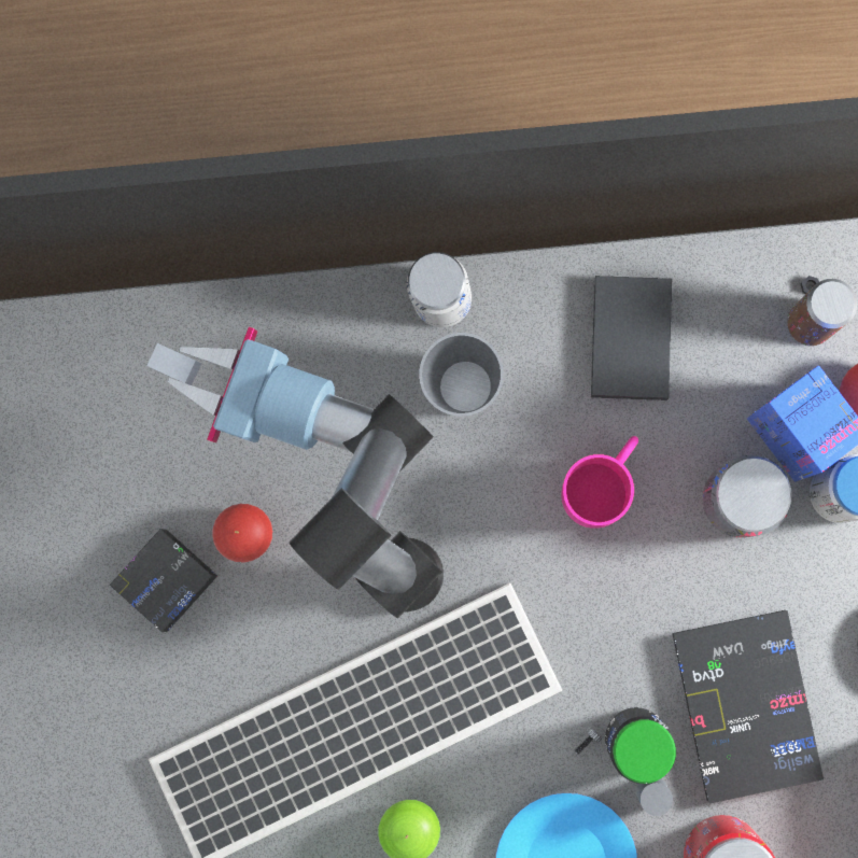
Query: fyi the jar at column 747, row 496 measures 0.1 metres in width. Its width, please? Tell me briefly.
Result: 0.1 metres wide.
